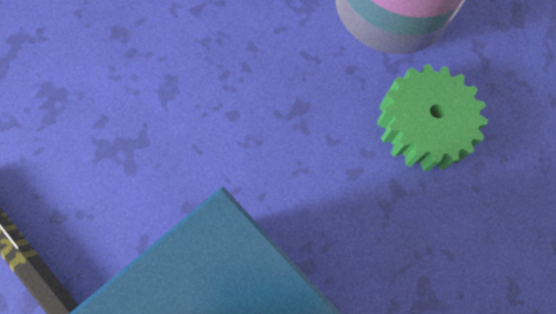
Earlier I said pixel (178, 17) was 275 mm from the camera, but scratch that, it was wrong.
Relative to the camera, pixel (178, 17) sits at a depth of 199 mm.
